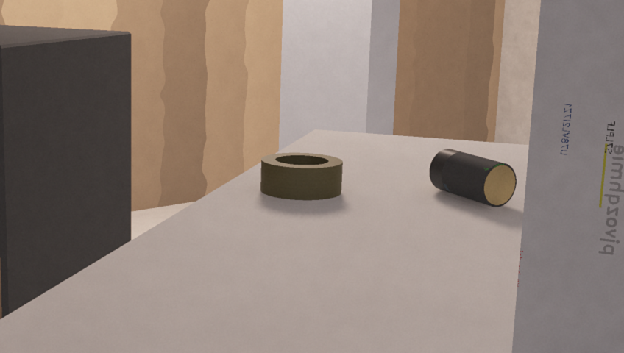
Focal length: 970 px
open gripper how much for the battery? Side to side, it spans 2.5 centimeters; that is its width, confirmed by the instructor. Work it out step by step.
Actual size ≈ 2.5 cm (from the question)
There's nothing to calculate: the width is 2.5 cm.
